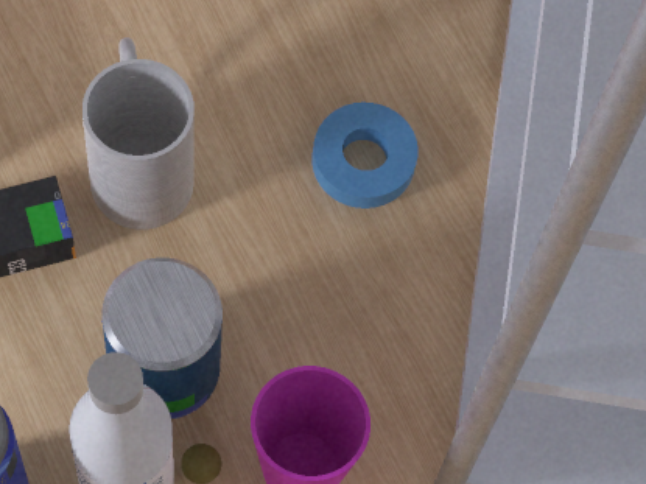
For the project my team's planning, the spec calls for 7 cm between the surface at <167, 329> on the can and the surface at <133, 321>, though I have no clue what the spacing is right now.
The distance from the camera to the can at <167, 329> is 122 cm.
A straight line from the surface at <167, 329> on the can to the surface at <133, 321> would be 2 cm long.
